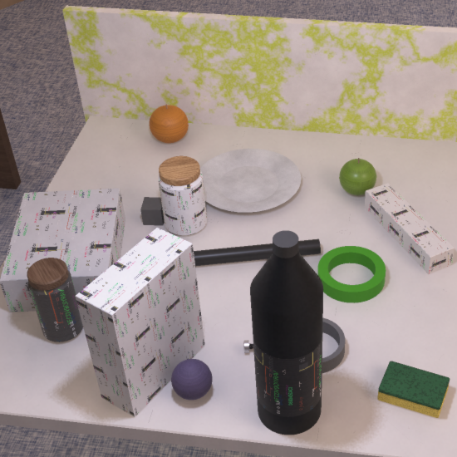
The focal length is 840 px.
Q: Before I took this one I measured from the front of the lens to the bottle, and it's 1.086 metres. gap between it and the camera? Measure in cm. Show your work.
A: Distance = 108.6 cm (your figure)
Answer: 108.6 cm
